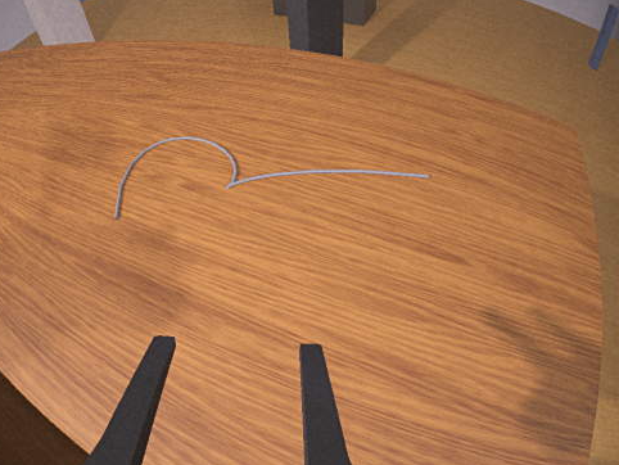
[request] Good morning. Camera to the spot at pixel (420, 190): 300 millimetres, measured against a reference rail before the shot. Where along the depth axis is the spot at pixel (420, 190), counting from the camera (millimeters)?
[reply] The answer is 300 millimetres.
